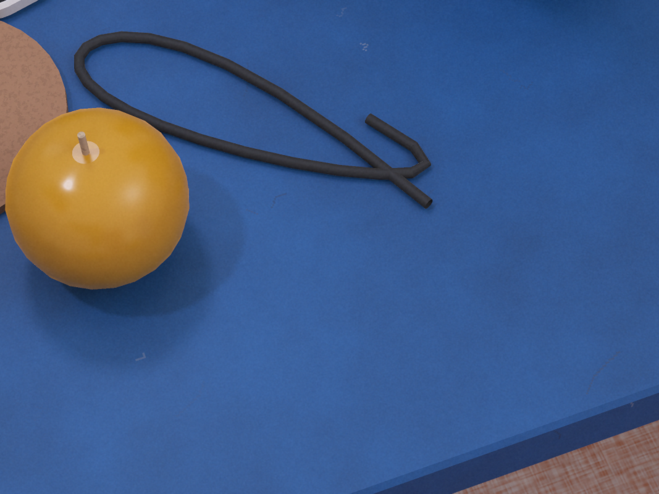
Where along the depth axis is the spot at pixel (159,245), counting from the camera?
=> about 539 mm
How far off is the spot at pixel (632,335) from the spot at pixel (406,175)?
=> about 100 mm
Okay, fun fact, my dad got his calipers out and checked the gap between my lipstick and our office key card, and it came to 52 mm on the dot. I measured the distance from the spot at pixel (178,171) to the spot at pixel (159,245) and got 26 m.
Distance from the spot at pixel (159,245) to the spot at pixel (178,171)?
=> It looks closer to 26 mm, so I'd double-check that 26 m.
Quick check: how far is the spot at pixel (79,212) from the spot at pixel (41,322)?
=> about 57 mm
